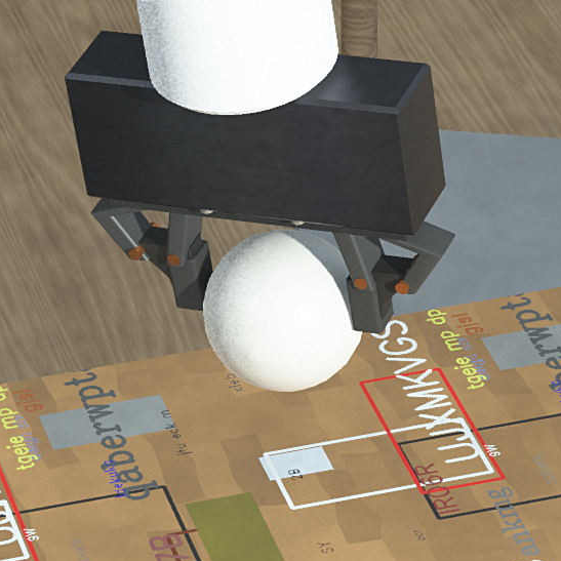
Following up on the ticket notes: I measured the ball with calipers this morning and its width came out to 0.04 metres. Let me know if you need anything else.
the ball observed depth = 1.06 metres.
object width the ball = 0.04 metres.
